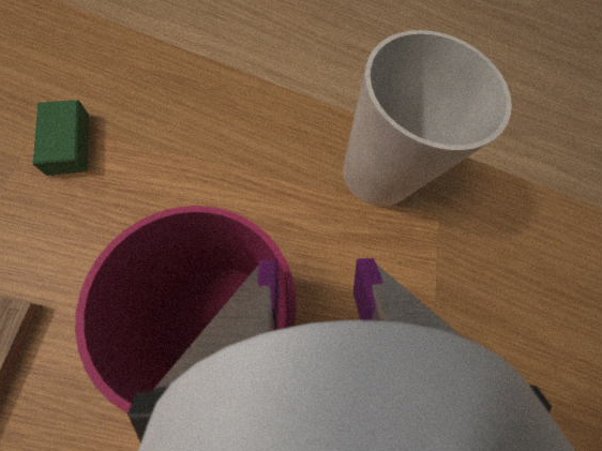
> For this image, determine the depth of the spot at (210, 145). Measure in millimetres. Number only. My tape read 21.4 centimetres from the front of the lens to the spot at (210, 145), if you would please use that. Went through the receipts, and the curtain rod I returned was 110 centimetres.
214
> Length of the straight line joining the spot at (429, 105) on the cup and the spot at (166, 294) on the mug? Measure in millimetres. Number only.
181
